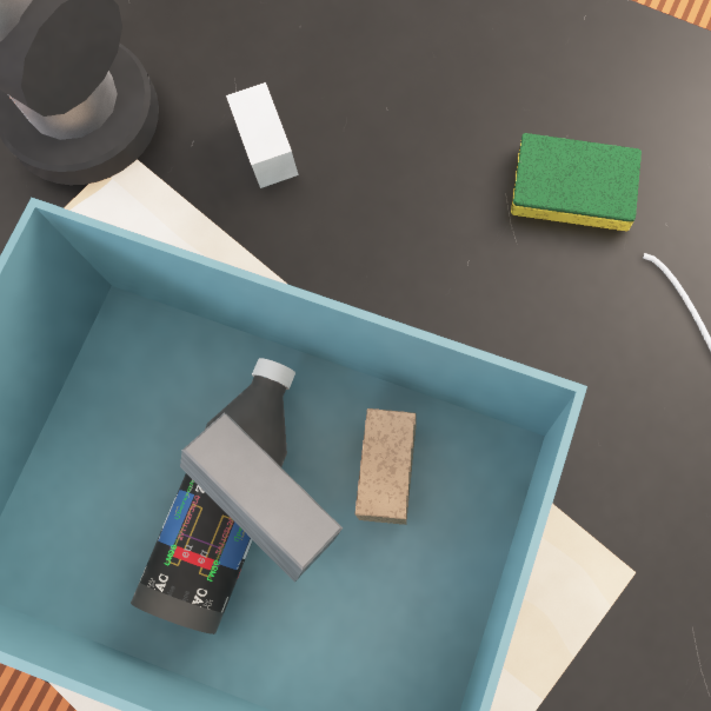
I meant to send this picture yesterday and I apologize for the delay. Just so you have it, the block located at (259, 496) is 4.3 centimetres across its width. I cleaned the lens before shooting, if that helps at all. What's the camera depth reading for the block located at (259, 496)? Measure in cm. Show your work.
True size = 4.3 cm (given)
Edges: (234, 520), (283, 471)
Size in pixels = √((283 − 234)² + (520 − 471)²) = 69 px
Focal length ≈ 980 px
Depth = focal length × true size ÷ size in pixels = 980 × 4.3 ÷ 69 = 61.1 cm
